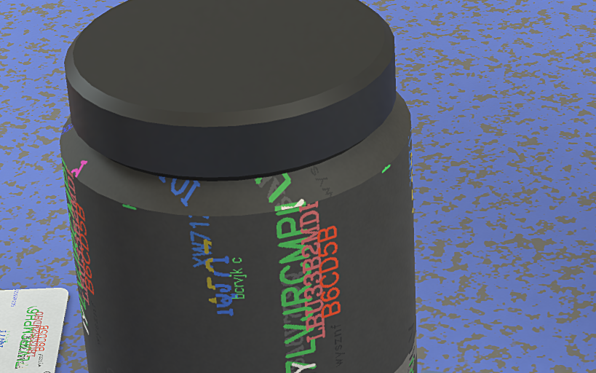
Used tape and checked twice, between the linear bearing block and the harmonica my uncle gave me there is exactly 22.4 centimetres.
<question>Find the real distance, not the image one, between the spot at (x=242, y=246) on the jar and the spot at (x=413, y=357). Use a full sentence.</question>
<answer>The 3D distance between the spot at (x=242, y=246) on the jar and the spot at (x=413, y=357) comes to 6.4 centimetres.</answer>
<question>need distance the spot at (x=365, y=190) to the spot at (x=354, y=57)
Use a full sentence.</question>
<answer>A string stretched from the spot at (x=365, y=190) to the spot at (x=354, y=57) would measure 2.6 centimetres.</answer>
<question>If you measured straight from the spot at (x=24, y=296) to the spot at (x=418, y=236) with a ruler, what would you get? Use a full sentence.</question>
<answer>Going straight from the spot at (x=24, y=296) to the spot at (x=418, y=236) covers 11 centimetres.</answer>
